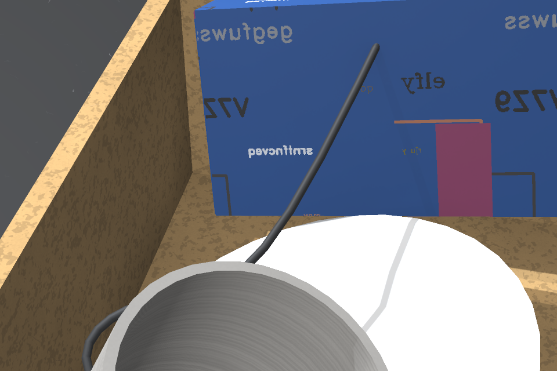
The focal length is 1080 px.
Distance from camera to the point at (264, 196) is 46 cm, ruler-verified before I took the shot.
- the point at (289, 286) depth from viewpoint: 29.4 cm
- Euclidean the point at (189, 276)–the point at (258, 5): 18.6 cm
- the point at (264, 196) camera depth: 46 cm
